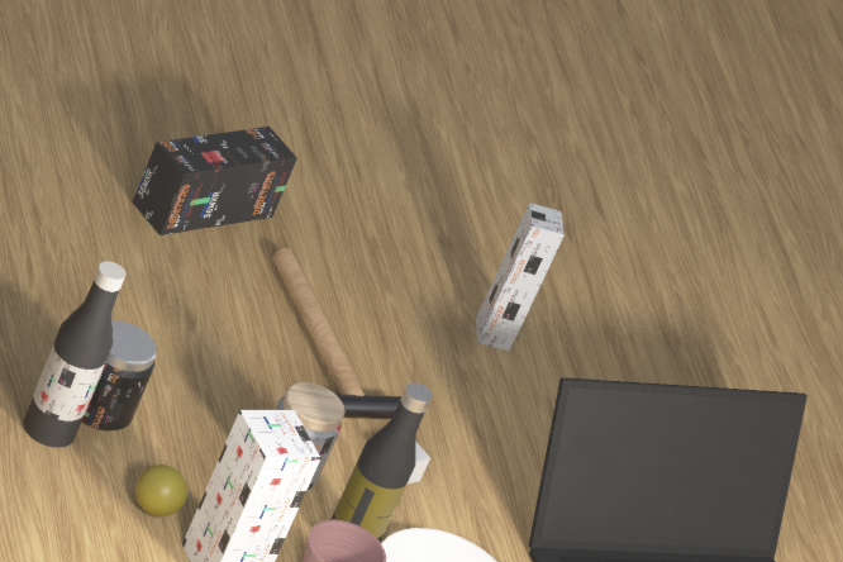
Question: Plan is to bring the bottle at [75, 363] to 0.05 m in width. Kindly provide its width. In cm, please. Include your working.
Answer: Depth ≈ 482.2 cm
Opposite edges: (53, 343), (104, 363)
Size in pixels = √((104 − 53)² + (363 − 343)²) = 55 px
Focal length ≈ 4450 px
Real size = depth × size in pixels / focal length = 482.2 × 55 / 4450 = 6.0 cm
